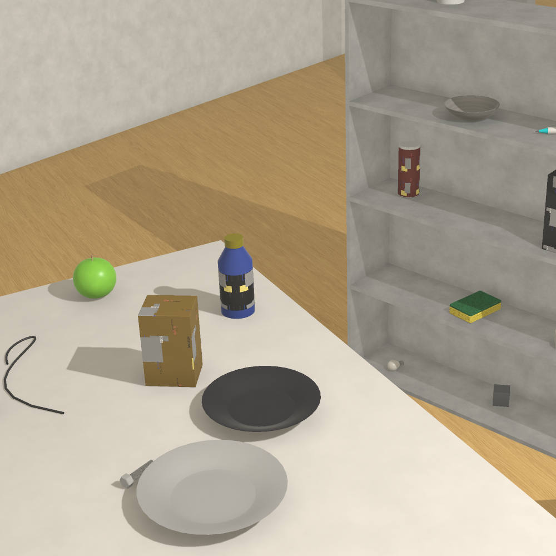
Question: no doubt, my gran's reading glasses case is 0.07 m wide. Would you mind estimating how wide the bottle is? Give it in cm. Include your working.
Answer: Depth ≈ 172.6 cm
Endpoints: (218, 277), (252, 275)
Span in pixels = √((252 − 218)² + (277 − 275)²) = 34 px
Focal length ≈ 1080 px
True span = depth × span in pixels ÷ focal length = 172.6 × 34 ÷ 1080 = 5.4 cm
